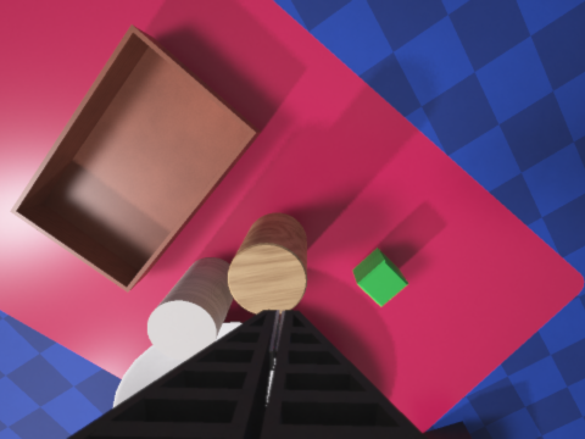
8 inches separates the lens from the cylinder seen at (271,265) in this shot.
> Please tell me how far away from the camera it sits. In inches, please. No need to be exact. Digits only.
8
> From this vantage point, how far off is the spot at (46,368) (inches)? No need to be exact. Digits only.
13
